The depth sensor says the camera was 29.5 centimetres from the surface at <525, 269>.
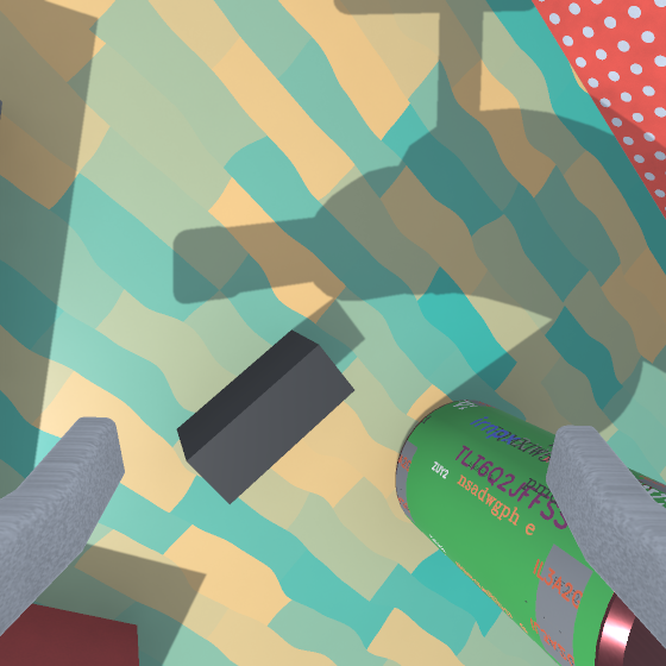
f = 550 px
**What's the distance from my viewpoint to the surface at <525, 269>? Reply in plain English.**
The camera sees the surface at <525, 269> at a depth of 29.5 centimetres.

